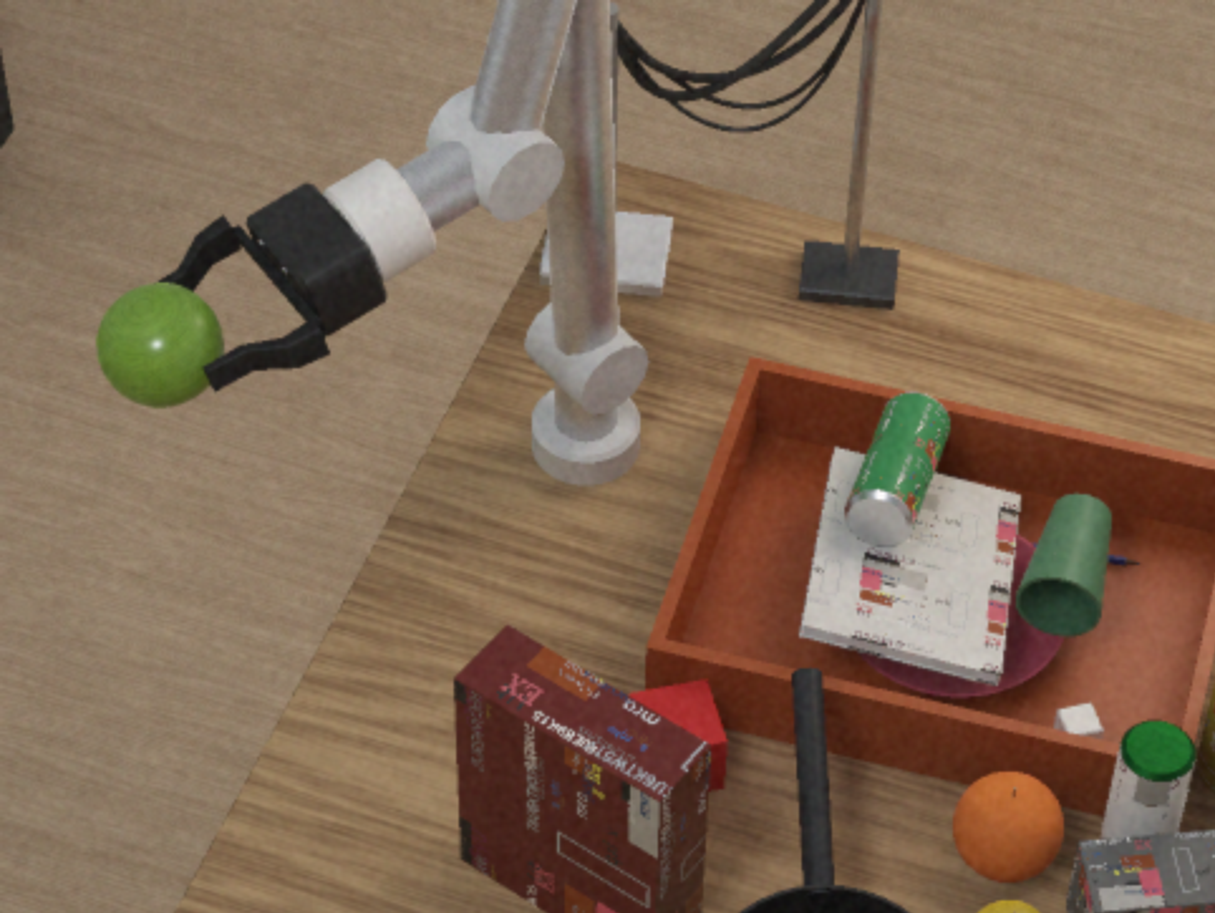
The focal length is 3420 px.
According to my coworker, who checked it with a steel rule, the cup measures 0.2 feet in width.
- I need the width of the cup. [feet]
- 0.2 feet
